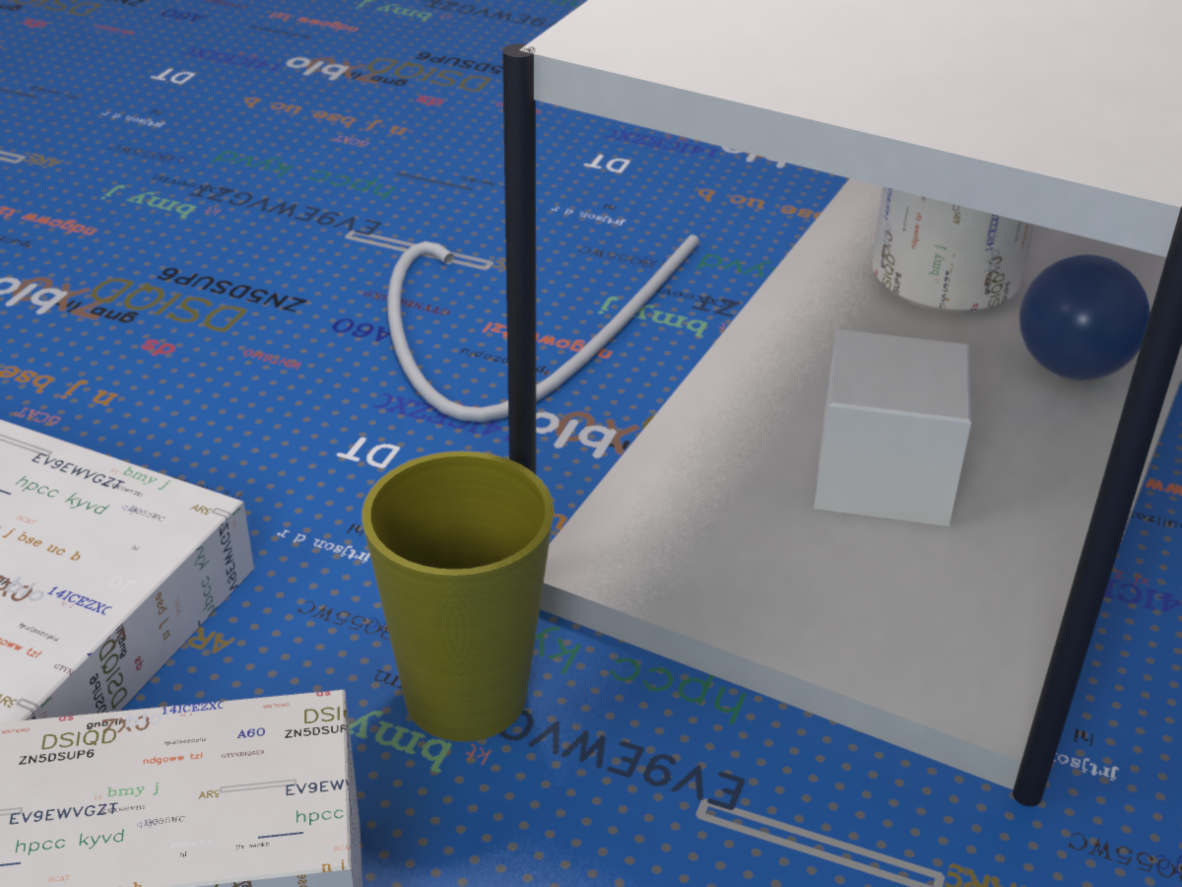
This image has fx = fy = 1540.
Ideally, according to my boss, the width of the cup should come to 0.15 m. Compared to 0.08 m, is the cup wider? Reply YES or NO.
NO
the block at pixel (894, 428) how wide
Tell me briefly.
The block at pixel (894, 428): about 0.058 m.
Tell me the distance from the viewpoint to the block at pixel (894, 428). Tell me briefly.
About 0.628 m.
